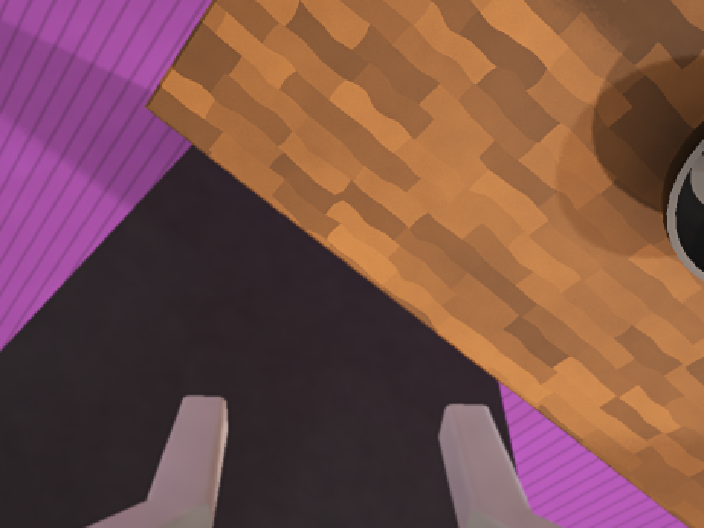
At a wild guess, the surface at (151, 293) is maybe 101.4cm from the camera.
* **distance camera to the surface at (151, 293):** 72.7cm.
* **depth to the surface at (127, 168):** 123.8cm.
